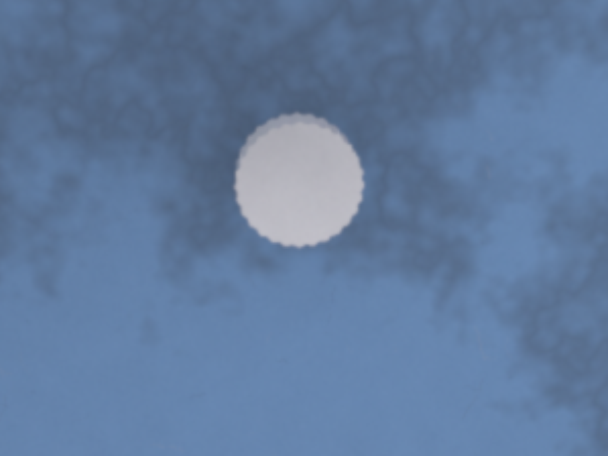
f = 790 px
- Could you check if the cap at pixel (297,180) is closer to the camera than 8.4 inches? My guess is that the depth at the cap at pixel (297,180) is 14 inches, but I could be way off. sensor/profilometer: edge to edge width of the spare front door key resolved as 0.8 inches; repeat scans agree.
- No.
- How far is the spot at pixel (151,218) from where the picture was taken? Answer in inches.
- 11.4 inches.
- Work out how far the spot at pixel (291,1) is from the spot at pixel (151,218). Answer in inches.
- 3.6 inches.
